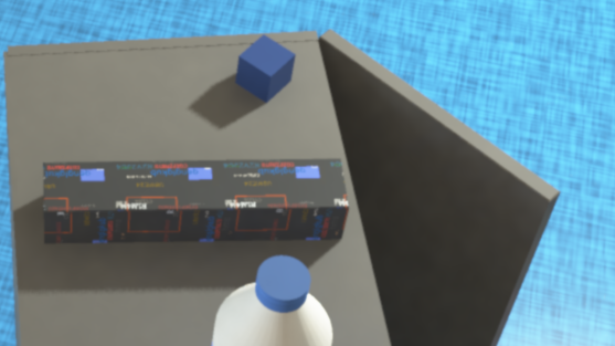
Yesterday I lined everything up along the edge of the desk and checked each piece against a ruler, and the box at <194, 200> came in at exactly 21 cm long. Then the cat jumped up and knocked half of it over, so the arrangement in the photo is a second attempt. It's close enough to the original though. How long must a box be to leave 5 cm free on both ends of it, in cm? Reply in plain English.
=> Going by the figure you gave, it's 31 cm.
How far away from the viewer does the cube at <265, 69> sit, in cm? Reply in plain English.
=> Depth: 115.1 cm.
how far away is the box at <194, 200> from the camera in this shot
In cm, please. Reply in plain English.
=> Depth: 106.1 cm.
